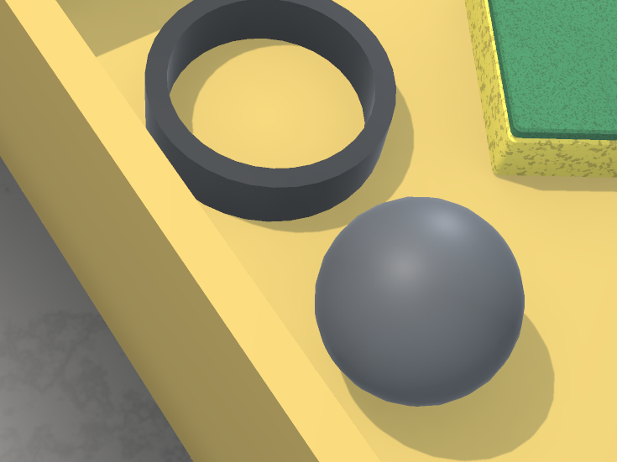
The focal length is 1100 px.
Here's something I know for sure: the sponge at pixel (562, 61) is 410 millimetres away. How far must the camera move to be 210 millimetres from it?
That would be 200 millimetres.
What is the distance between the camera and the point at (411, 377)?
329 millimetres from the camera.
